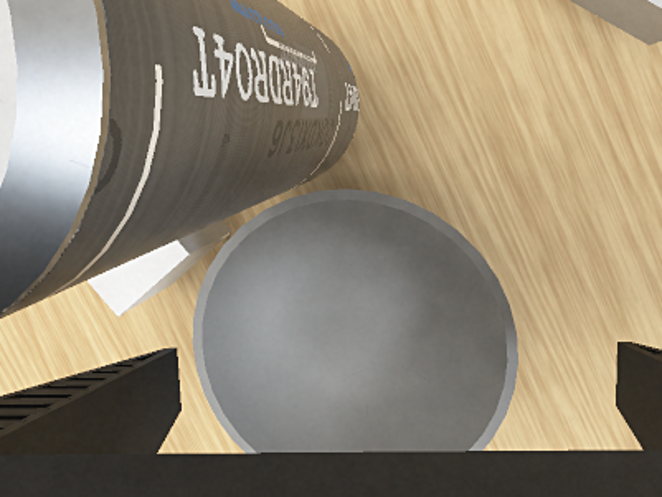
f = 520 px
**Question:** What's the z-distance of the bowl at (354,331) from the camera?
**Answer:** Its depth is about 180 millimeters.

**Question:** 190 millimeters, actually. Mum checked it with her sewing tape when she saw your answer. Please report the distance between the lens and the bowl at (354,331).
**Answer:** The answer is 190 millimeters.

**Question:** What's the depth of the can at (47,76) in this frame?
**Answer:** The depth is 43 millimeters.

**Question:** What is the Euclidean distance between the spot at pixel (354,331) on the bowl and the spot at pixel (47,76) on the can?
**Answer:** Straight line: 157 millimeters.

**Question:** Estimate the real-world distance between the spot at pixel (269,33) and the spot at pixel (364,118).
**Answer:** I get 90 millimeters.

